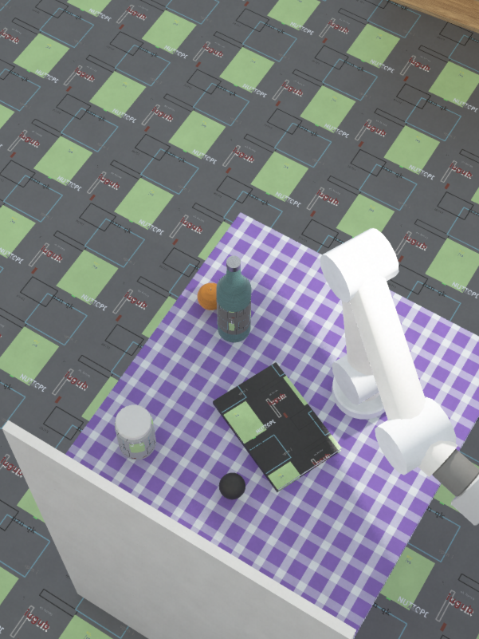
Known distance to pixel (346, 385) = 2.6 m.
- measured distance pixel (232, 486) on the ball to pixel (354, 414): 0.3 m
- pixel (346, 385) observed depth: 2.6 m
